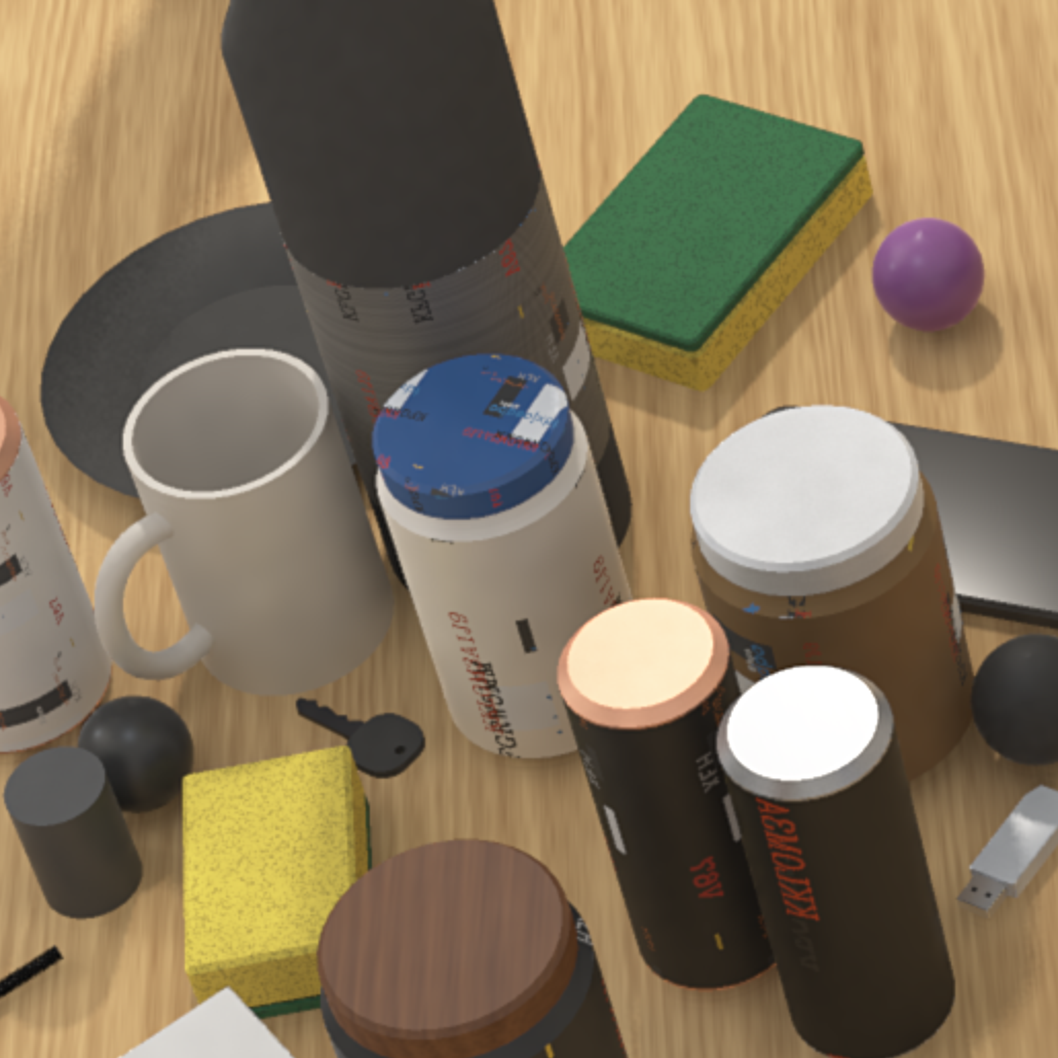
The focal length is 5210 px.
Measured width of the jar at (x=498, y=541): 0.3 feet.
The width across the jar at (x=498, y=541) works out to 0.3 feet.
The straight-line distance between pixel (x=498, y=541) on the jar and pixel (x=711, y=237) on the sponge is 1.1 feet.
